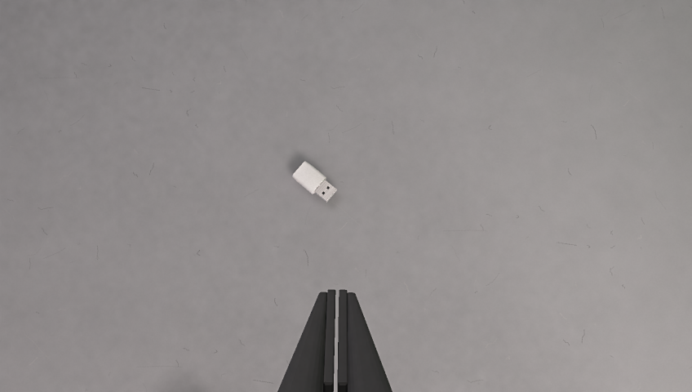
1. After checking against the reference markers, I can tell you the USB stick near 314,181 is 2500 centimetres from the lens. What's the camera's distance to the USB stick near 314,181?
I think there's been a mix-up: it looks like 40.3 centimetres, not 2500 centimetres.
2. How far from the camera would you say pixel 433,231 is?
40.2 centimetres
